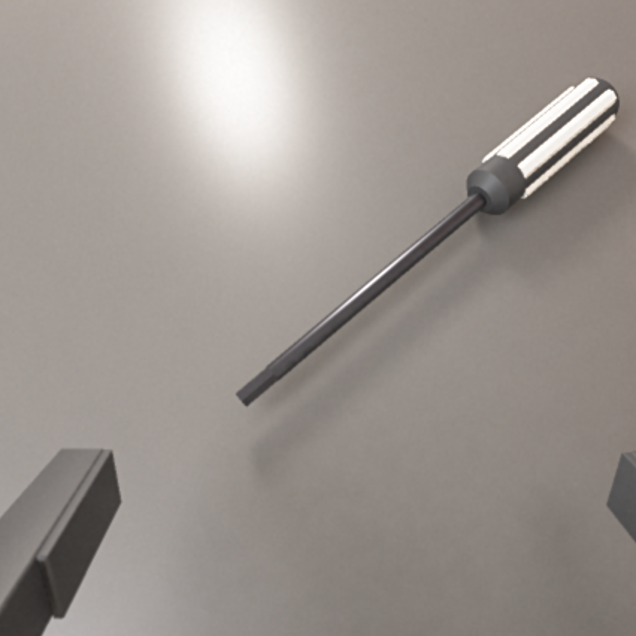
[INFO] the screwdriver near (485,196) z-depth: 0.139 meters
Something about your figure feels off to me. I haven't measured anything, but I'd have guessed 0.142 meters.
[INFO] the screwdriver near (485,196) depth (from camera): 0.139 meters
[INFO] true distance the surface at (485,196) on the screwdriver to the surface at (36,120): 0.161 meters
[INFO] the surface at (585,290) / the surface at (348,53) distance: 0.118 meters
